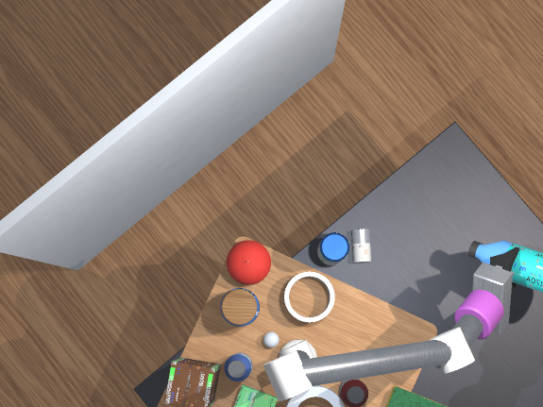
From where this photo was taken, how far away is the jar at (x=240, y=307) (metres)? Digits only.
2
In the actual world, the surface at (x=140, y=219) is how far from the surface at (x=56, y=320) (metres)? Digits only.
0.3
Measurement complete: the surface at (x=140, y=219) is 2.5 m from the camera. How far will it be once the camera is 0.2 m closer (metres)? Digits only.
2.3
